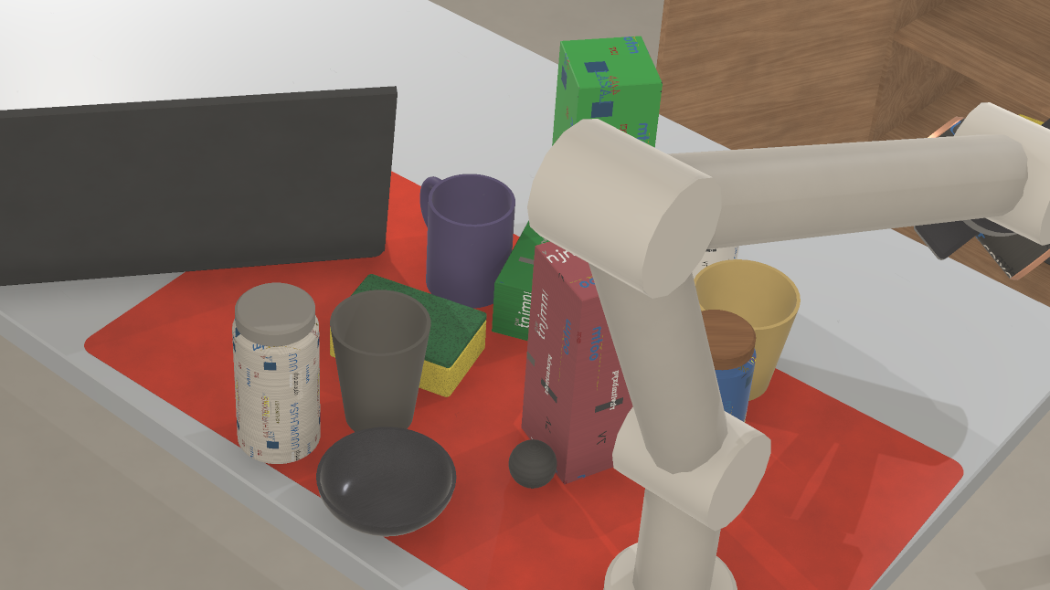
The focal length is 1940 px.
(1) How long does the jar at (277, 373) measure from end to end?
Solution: Somewhere around 0.14 m.
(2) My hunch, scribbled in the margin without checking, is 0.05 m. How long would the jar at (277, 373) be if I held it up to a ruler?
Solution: Approximately 0.14 m.
